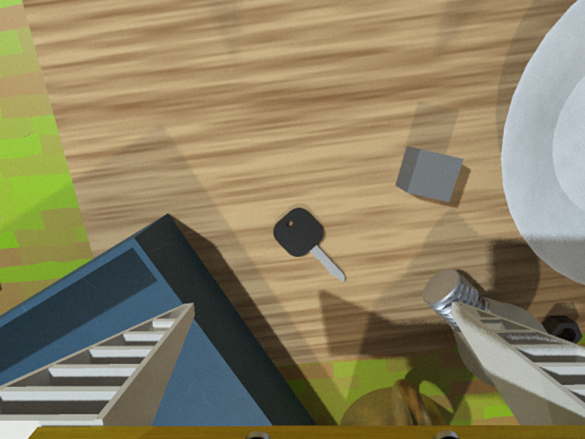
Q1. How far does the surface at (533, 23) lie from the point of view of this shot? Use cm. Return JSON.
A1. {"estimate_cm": 20}

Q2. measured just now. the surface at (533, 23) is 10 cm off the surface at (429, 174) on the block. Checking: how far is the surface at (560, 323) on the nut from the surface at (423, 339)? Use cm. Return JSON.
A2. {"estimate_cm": 8}

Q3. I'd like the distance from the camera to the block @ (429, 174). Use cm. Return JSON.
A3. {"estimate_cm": 20}

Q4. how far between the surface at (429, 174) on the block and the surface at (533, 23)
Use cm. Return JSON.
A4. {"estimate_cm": 10}

